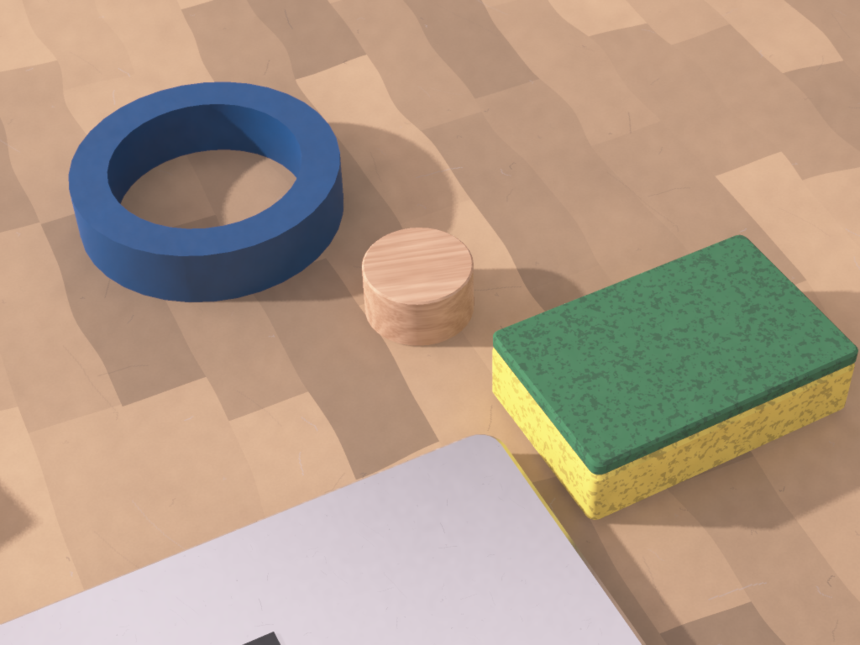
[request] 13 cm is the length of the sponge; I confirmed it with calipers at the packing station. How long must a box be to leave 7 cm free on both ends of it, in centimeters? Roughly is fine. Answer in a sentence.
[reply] Going by the figure you gave, it's 27 cm.
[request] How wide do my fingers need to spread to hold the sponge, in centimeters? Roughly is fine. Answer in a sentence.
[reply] The true width of the sponge is 9 cm.
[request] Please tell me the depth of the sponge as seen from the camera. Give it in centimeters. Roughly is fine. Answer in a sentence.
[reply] The distance between the lens and the sponge is 62 cm.
